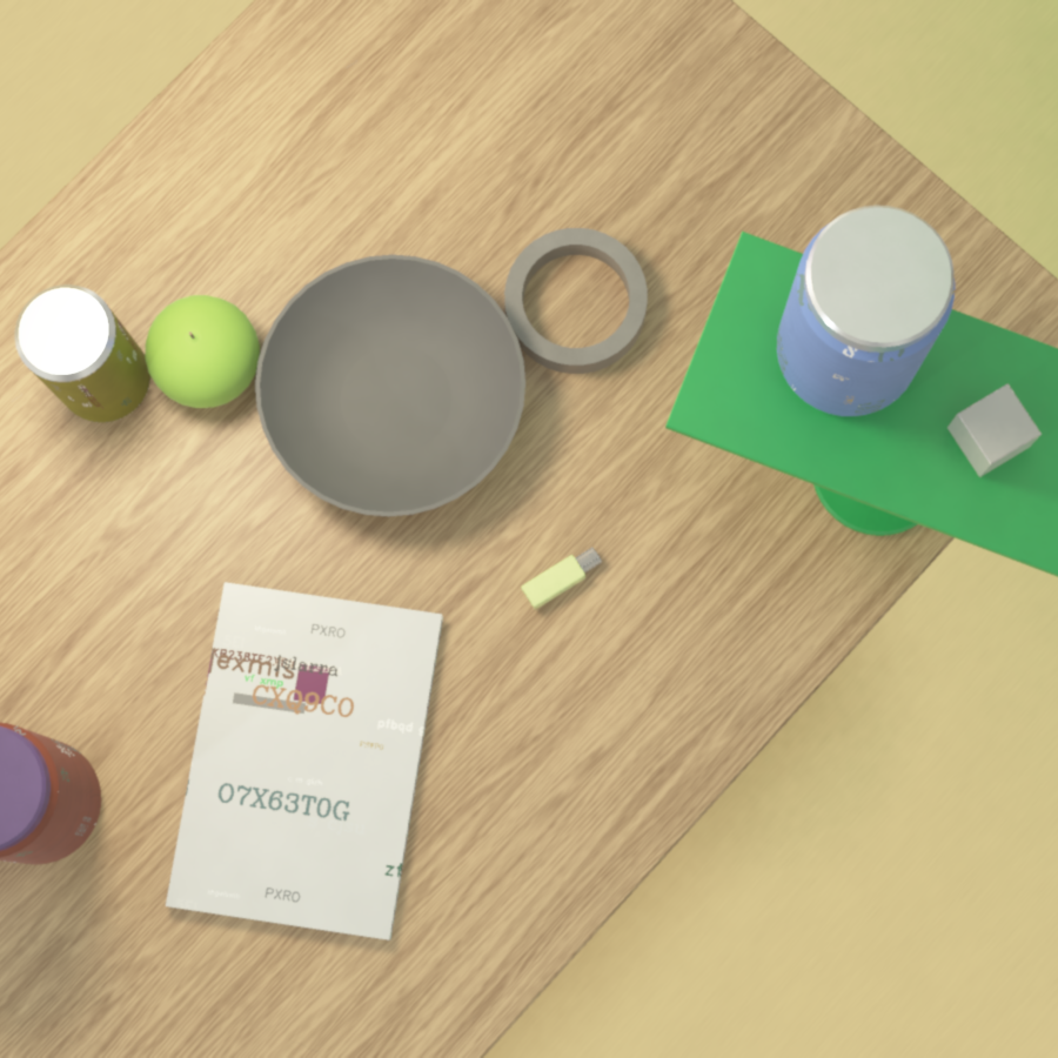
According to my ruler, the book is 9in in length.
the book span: 9in.
